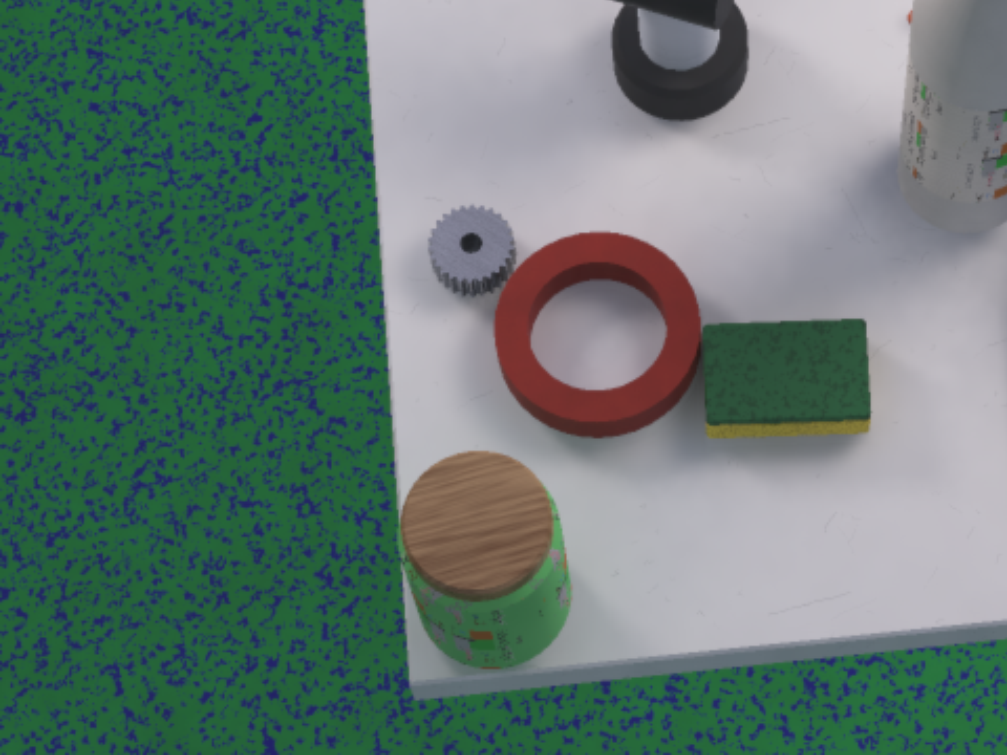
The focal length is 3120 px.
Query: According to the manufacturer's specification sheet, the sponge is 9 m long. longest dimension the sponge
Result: It looks closer to 9 centimetres, so I'd double-check that 9 m.
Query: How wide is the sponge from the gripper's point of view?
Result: Approx. 6 centimetres.
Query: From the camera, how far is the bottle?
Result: Approx. 157 centimetres.
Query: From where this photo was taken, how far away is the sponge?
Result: Approx. 168 centimetres.
